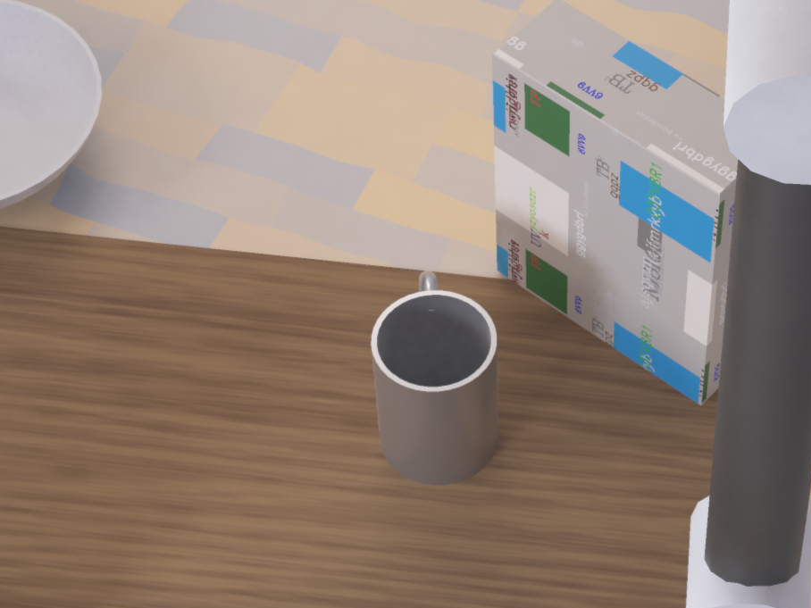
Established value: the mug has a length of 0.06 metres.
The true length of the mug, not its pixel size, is 0.06 metres.
